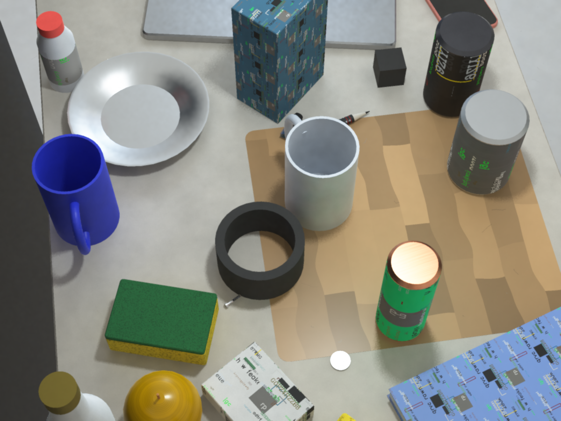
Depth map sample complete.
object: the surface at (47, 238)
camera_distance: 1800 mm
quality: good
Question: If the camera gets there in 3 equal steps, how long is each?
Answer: 600 mm

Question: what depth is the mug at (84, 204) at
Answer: 995 mm

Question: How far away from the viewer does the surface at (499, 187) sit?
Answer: 1092 mm

